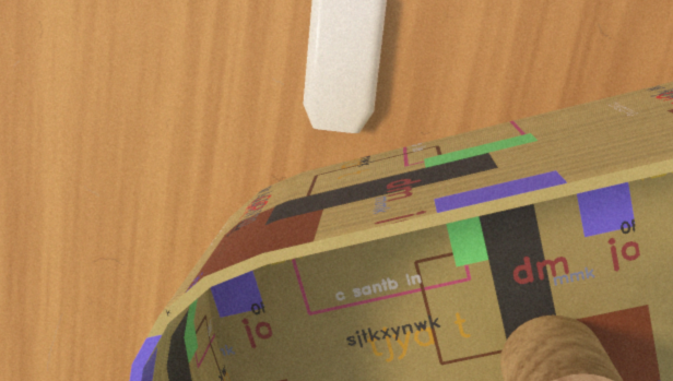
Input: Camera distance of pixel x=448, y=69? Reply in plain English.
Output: Roughly 0.187 meters.
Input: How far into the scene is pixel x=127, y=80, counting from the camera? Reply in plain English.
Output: I'd estimate 0.195 meters.
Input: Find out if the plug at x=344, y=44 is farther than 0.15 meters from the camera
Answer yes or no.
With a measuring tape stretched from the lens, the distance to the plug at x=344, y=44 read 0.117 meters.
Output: No
